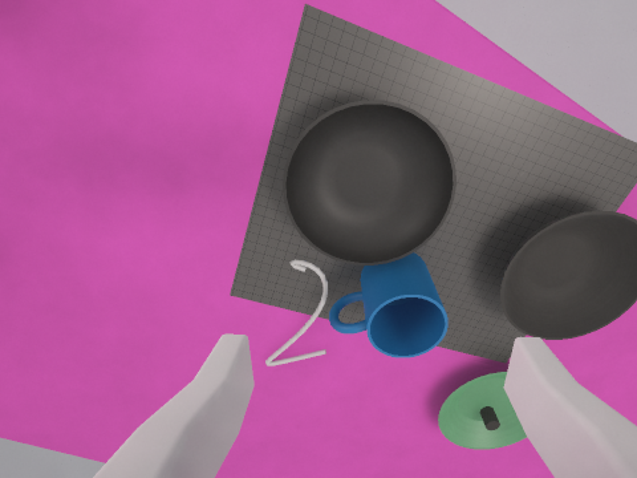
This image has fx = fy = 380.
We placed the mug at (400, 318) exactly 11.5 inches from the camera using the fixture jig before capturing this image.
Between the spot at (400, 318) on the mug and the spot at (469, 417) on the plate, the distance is 6.6 inches.
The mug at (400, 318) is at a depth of 11.5 inches.
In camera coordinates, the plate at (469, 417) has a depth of 14.6 inches.
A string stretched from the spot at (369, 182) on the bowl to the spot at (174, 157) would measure 5.1 inches.
